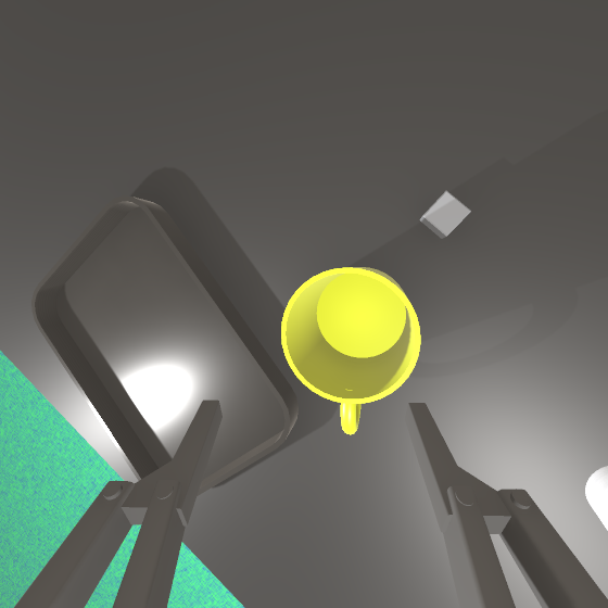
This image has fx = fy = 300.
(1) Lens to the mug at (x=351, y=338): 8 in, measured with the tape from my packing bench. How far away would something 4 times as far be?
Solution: 32 in.
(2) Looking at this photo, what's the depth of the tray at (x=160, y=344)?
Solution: About 10 in.
